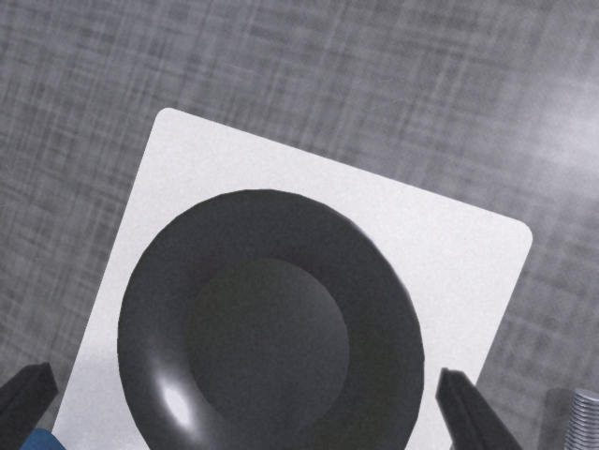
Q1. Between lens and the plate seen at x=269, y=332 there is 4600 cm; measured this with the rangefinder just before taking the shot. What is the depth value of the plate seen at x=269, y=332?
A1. That 4600 cm doesn't fit this picture. I'd estimate 21.8 cm.

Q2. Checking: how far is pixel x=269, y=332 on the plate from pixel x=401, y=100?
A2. Close to 14.3 cm.

